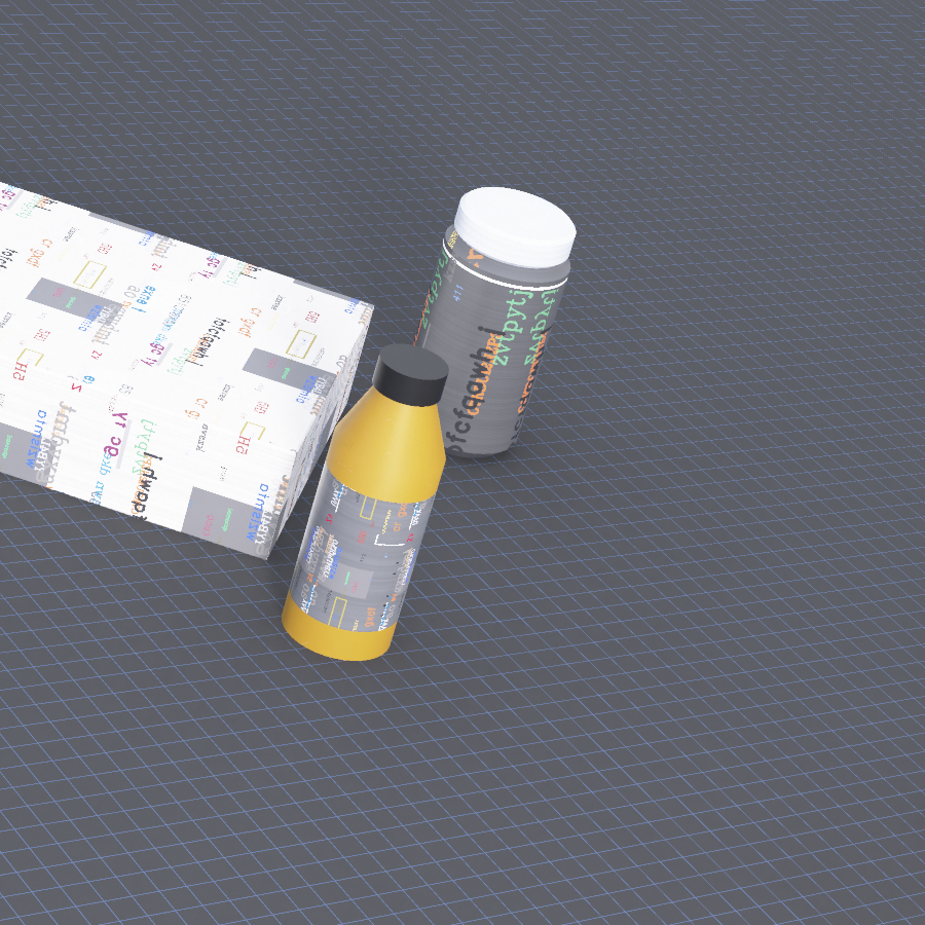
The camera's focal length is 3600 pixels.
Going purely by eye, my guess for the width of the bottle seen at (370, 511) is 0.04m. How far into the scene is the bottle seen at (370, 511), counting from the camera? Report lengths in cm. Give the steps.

Physical size ≈ 4.8 cm
Endpoints: (319, 485), (427, 517)
Size in the image = √((427 - 319)² + (517 - 485)²) = 113 px
Depth = focal length · physical size / size in the image = 3600 · 4.8 / 113 = 152.9 cm
